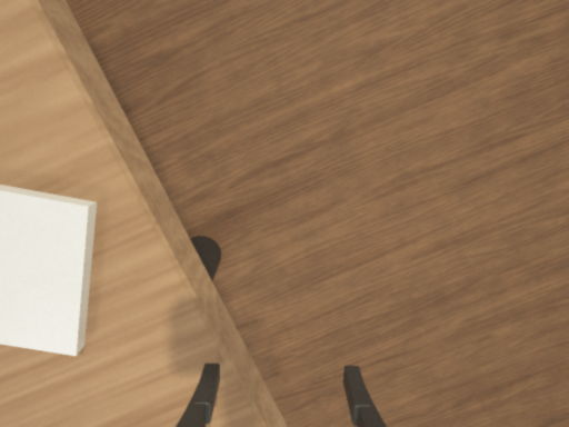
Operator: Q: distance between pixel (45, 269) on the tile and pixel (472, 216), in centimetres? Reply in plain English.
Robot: That's roughly 93 centimetres.
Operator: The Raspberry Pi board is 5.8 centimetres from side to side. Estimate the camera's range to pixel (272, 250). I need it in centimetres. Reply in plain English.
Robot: Close to 94 centimetres.
